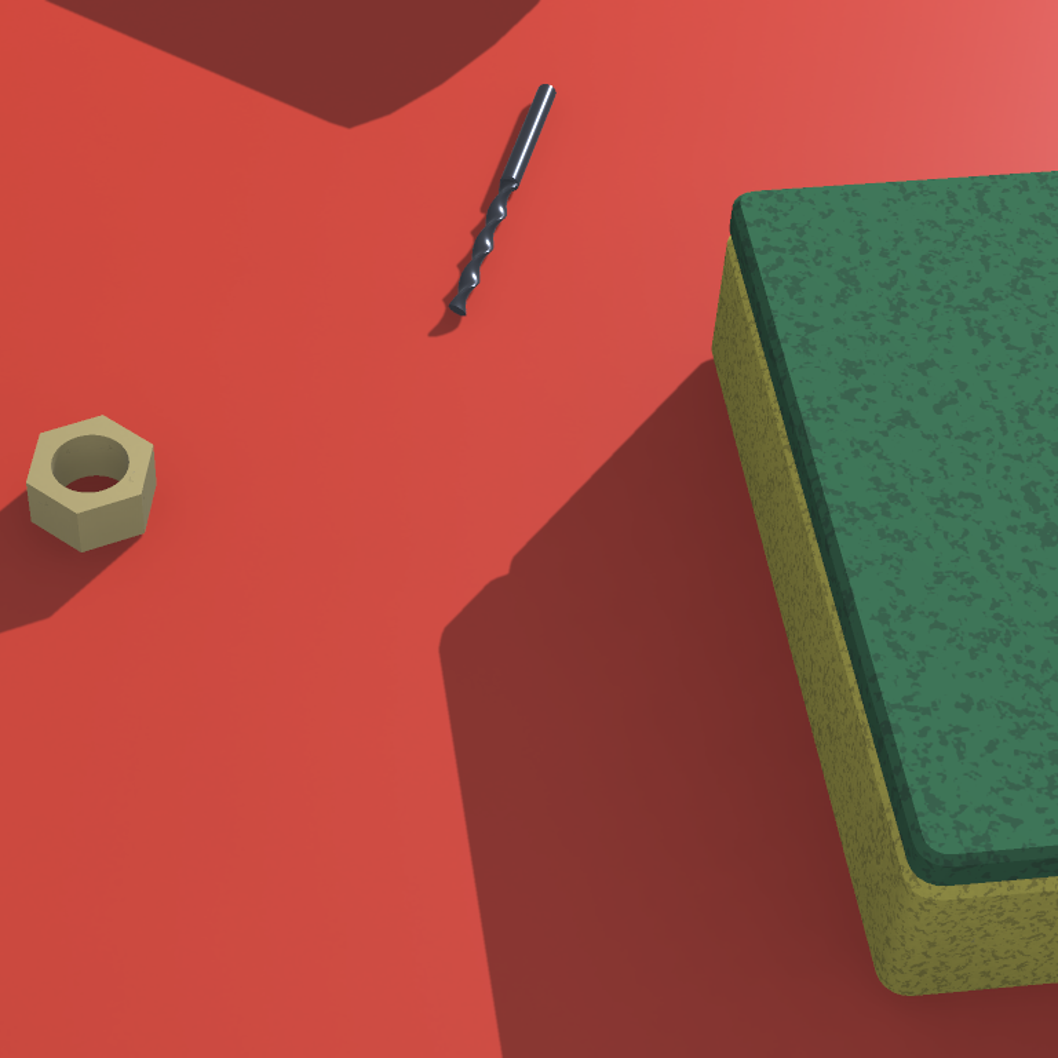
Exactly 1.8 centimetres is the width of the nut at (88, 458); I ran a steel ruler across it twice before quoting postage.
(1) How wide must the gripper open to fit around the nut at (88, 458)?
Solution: 1.8 centimetres, as you mentioned.
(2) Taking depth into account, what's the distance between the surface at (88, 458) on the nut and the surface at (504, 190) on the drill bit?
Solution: 8.3 centimetres
